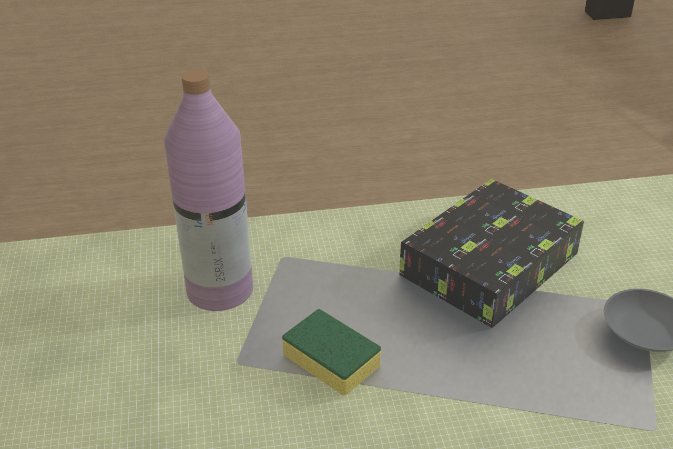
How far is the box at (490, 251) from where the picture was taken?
109.3 centimetres
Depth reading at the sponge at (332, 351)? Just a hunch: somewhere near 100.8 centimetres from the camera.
98.5 centimetres
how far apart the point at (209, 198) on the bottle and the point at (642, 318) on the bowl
55.7 centimetres
